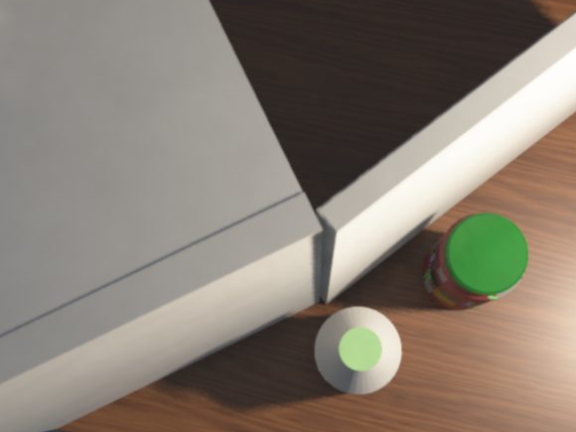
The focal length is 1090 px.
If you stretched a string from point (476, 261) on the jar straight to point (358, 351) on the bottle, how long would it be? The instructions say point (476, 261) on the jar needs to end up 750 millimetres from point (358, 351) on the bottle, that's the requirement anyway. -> Just about 104 millimetres.
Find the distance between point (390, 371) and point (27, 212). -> Approximately 400 millimetres.
